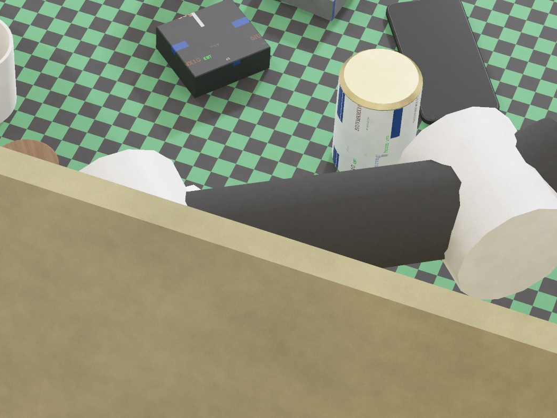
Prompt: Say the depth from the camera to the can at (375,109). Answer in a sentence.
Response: The range from the camera to the can at (375,109) is 2.02 metres.

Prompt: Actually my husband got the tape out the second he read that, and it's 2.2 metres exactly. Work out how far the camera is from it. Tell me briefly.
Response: The depth of the can at (375,109) is 2.2 metres.

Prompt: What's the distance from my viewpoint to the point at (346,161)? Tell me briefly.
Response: The depth of the point at (346,161) is 2.27 metres.

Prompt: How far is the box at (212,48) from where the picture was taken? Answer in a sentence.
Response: The box at (212,48) has a depth from the camera of 2.36 metres.

